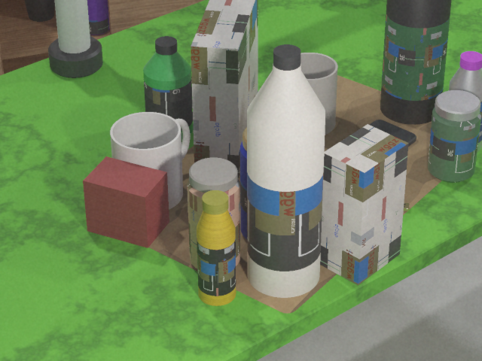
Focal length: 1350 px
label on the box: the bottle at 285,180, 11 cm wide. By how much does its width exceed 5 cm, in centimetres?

6

